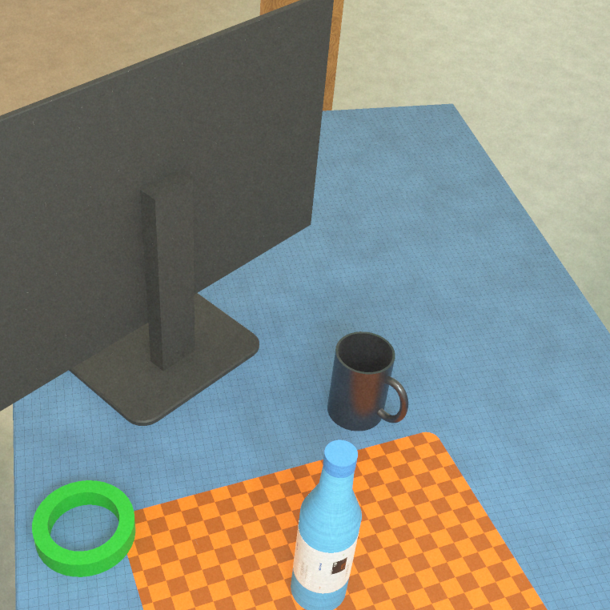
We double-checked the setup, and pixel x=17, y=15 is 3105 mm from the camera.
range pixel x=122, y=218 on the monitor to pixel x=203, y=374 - 242 mm
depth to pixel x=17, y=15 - 3105 mm
